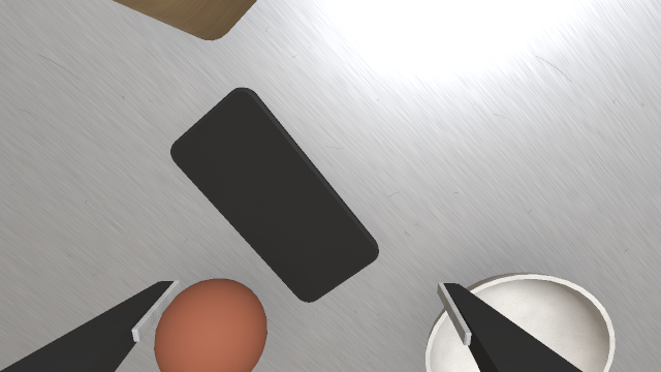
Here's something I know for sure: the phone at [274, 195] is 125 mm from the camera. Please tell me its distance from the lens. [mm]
That's 125 millimeters.
